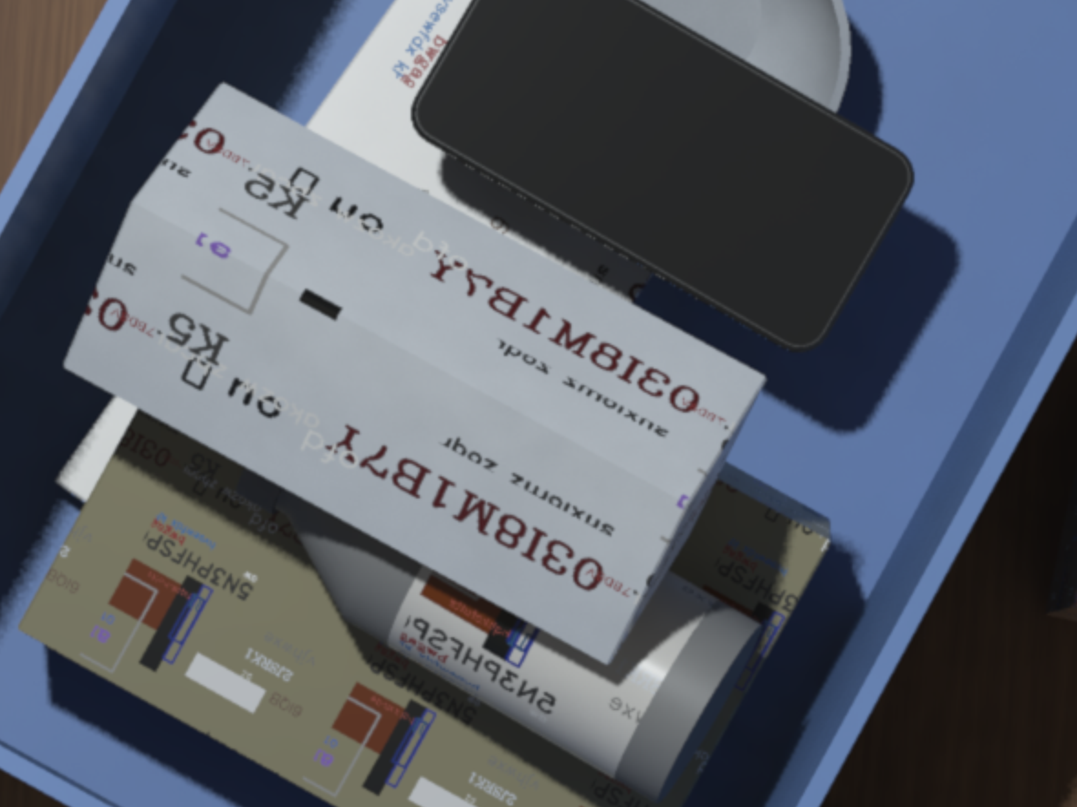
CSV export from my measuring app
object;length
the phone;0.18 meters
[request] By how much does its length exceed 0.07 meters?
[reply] 0.11 meters.
